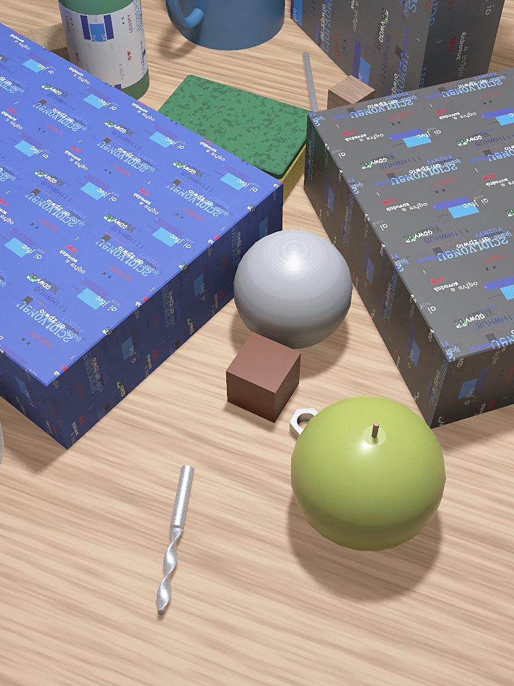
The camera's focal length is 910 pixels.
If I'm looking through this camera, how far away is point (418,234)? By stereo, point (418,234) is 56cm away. 56cm
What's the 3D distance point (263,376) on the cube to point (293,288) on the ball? About 5.6cm
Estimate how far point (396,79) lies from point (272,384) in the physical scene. About 29.9cm
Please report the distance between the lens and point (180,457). About 55cm
